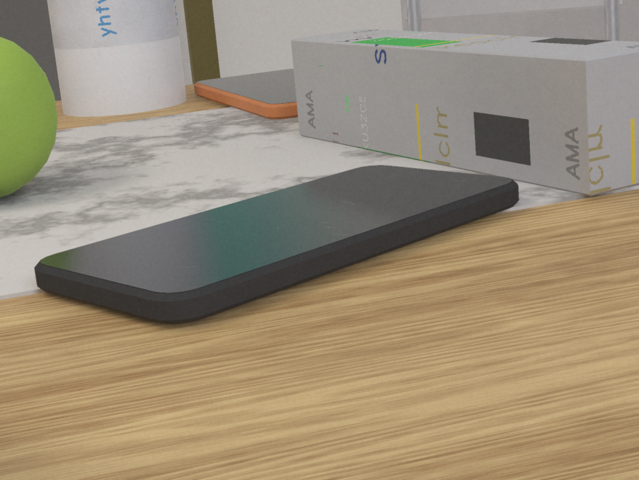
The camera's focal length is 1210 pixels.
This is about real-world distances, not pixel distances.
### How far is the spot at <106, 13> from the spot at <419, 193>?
36.1 cm.

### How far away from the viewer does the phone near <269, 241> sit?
34.9 cm.

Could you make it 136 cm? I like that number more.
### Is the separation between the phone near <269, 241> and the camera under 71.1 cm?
Yes.

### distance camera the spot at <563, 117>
40.5 cm.

